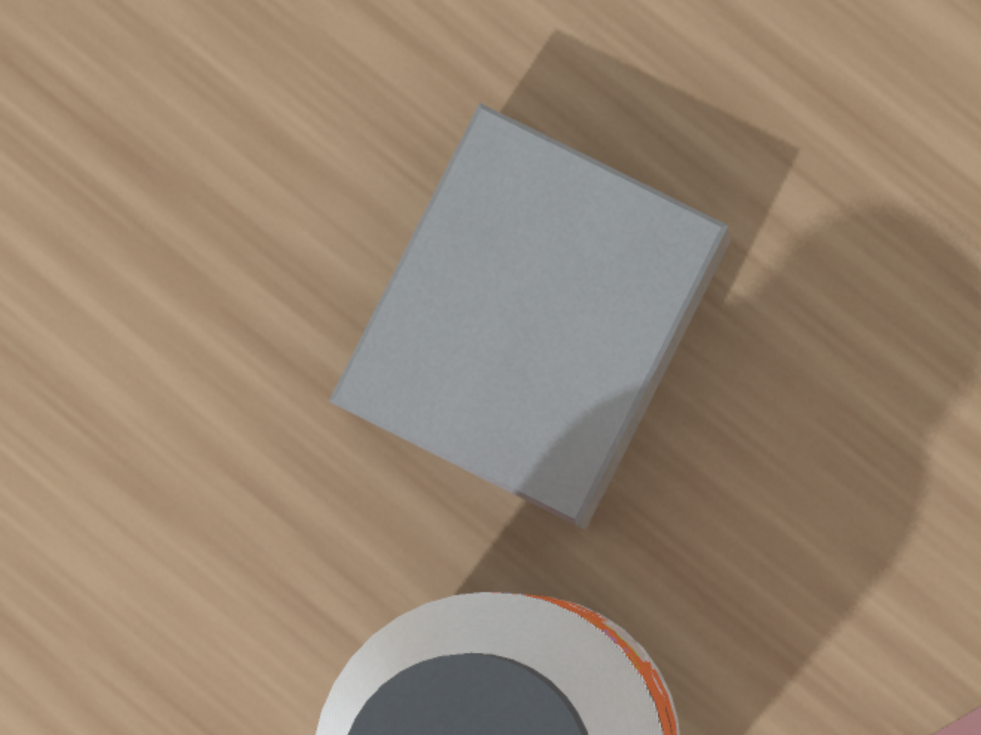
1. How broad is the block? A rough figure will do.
0.04 m
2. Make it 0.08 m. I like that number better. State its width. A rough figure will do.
0.04 m
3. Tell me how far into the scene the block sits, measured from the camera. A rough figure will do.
0.55 m
